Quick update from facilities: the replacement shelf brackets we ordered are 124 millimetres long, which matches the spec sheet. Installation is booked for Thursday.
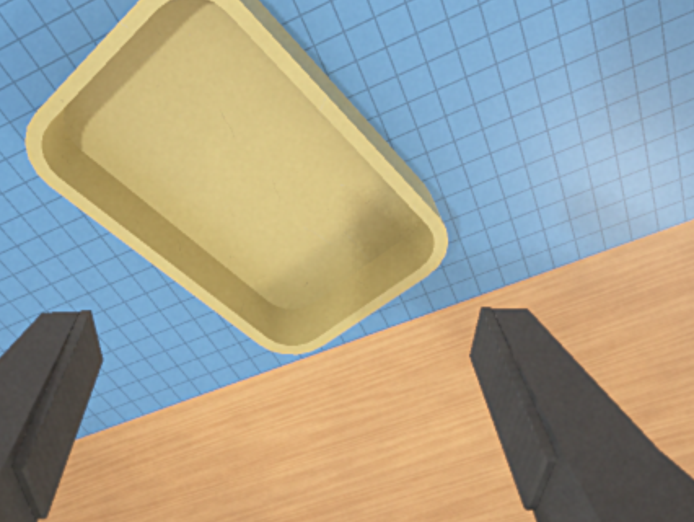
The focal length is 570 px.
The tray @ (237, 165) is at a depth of 286 millimetres.
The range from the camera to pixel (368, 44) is 259 millimetres.
